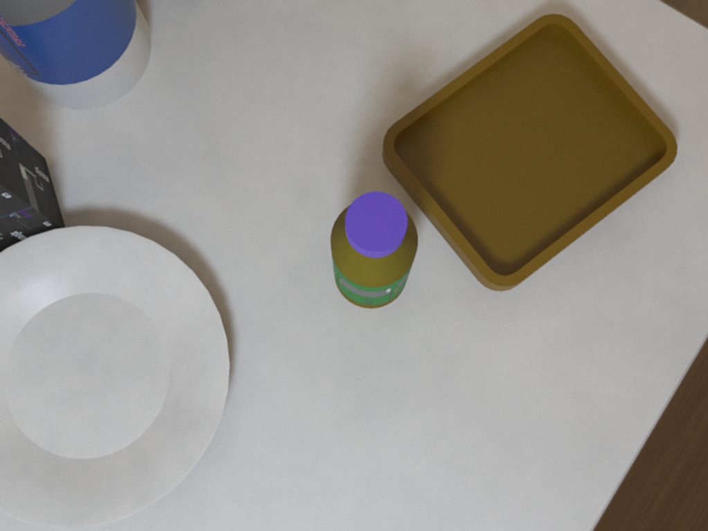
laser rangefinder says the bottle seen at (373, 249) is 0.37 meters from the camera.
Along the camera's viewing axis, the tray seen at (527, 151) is 0.5 meters out.
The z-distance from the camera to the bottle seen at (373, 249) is 0.37 meters.
